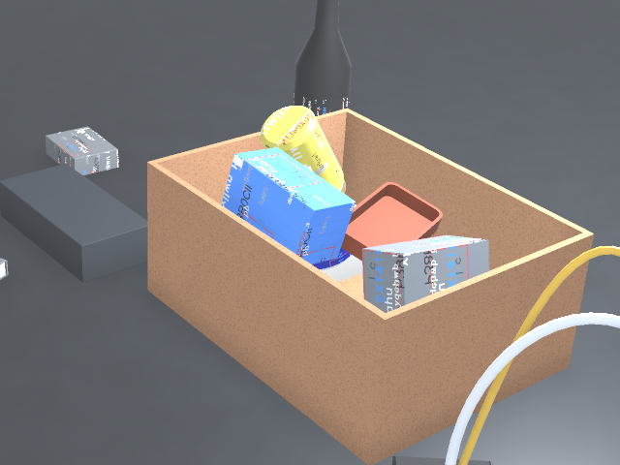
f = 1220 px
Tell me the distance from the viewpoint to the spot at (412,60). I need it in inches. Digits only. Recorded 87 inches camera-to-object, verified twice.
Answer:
87
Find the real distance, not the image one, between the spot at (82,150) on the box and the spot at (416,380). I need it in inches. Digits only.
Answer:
28.8
